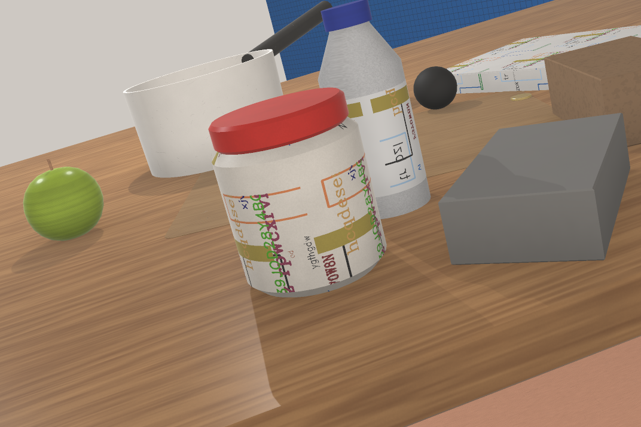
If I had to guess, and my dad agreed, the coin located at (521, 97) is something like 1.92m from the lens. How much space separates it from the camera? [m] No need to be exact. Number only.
0.68

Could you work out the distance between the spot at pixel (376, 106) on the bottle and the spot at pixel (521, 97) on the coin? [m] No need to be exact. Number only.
0.29

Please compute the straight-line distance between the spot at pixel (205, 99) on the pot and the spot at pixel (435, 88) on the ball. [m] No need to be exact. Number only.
0.23

